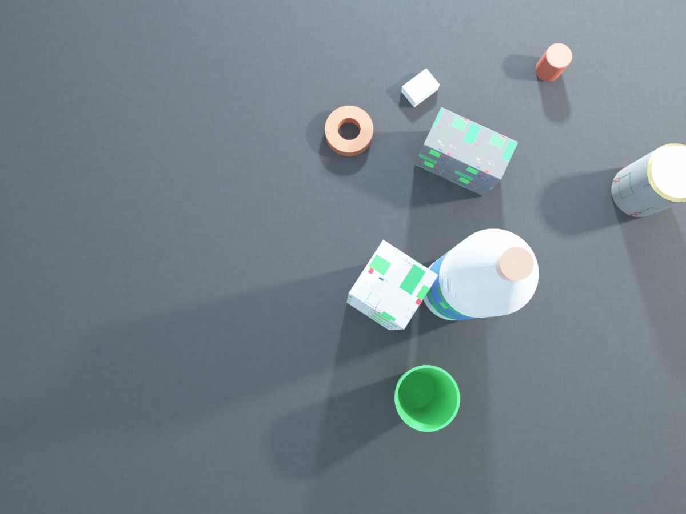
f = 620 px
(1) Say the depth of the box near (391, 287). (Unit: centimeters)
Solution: 64.9 centimeters.
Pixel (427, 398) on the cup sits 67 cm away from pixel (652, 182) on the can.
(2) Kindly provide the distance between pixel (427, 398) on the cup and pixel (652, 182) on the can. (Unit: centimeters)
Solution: 67 centimeters.
